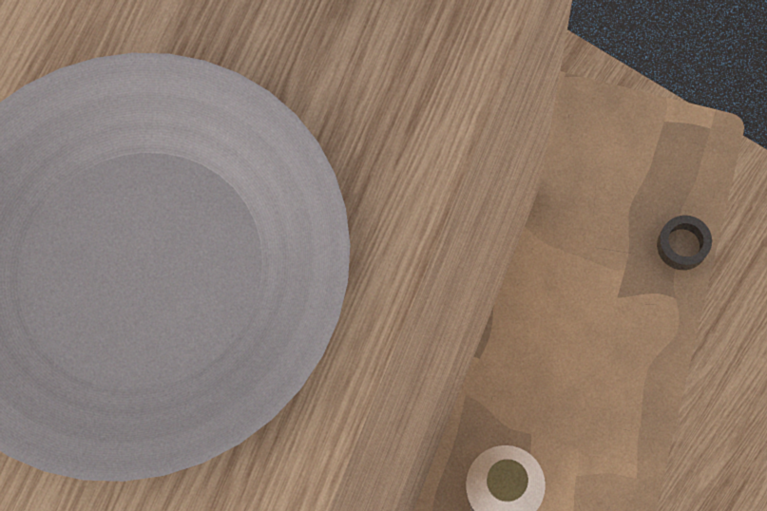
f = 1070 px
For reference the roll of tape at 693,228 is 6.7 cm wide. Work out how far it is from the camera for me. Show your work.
True span = 6.7 cm (from the question)
Edge pixels: (664, 262), (704, 222)
Apparent span = √((704 − 664)² + (262 − 222)²) = 57 px
Depth = focal length × true span / apparent span = 1070 × 6.7 / 57 = 125.8 cm
